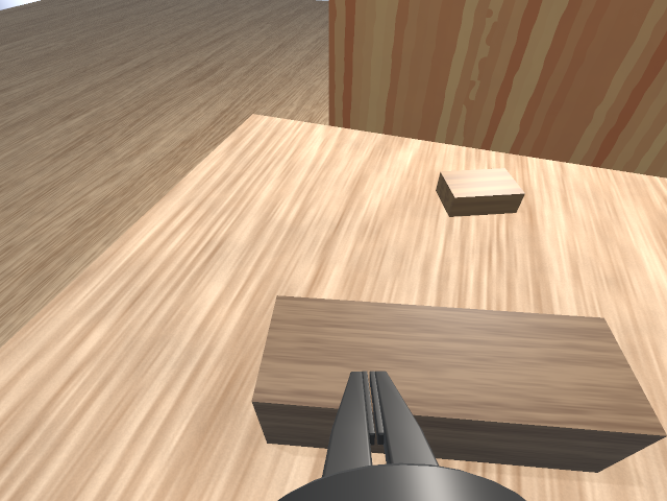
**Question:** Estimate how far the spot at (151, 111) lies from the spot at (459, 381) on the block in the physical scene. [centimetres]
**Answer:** 235

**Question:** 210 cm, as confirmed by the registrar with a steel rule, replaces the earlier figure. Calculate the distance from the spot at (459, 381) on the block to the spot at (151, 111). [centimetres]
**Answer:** 210

